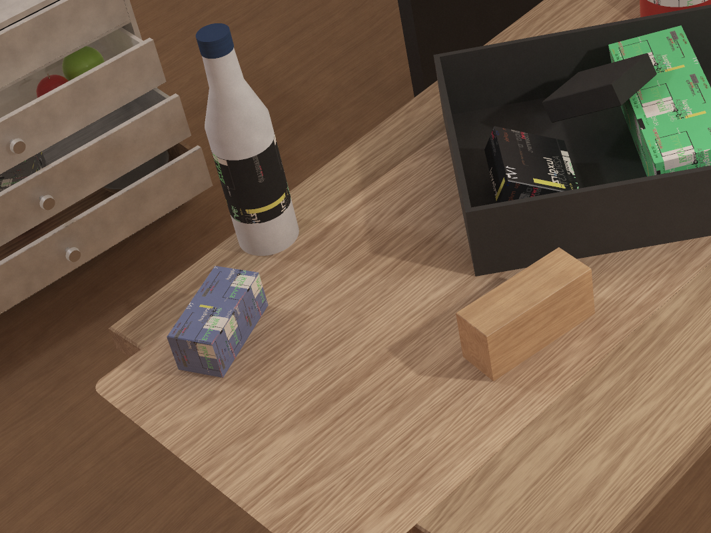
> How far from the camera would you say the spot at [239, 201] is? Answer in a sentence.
The spot at [239, 201] has a depth from the camera of 50.7 inches.
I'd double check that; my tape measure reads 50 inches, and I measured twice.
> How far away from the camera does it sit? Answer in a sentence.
The depth of the spot at [239, 201] is 50 inches.
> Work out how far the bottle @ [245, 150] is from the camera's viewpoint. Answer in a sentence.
The depth of the bottle @ [245, 150] is 48.4 inches.
